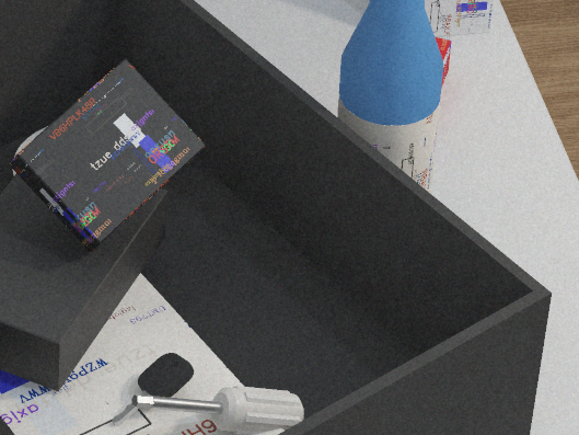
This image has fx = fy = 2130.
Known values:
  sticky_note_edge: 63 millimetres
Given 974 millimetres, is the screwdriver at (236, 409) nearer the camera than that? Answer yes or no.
No.

